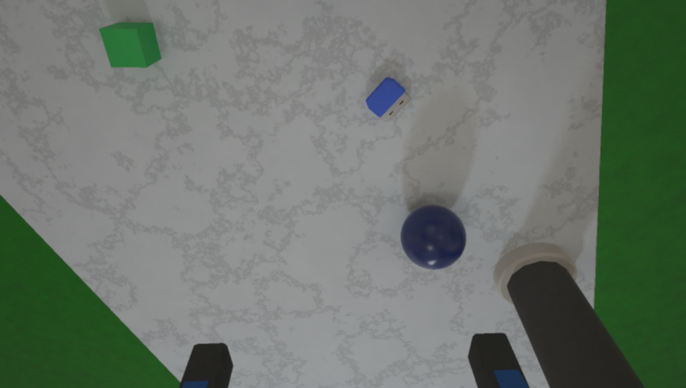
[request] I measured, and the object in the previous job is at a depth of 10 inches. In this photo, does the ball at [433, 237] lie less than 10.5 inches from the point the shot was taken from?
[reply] Nope.
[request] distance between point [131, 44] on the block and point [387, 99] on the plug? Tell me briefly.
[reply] They're about 8.4 inches apart.
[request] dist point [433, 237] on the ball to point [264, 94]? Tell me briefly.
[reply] Close to 8.1 inches.
